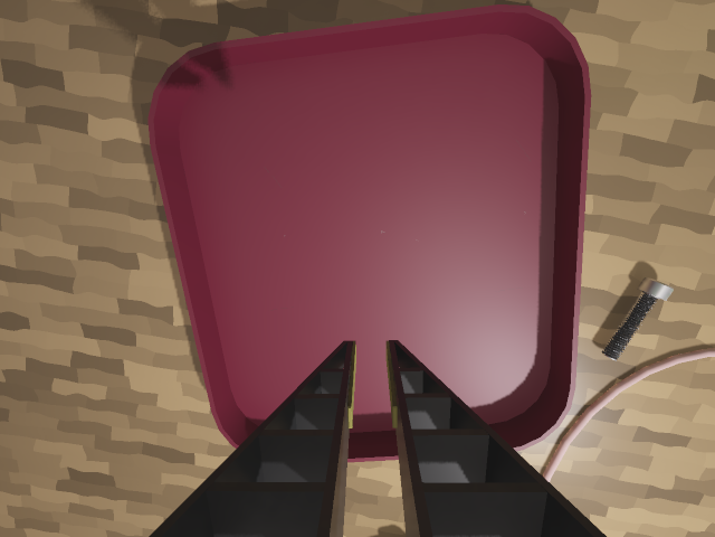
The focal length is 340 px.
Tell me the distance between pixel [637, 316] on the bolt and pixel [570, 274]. Roughly 7.3 centimetres.
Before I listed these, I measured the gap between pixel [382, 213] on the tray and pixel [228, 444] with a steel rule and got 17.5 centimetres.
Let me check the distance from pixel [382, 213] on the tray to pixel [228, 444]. 17.5 centimetres.
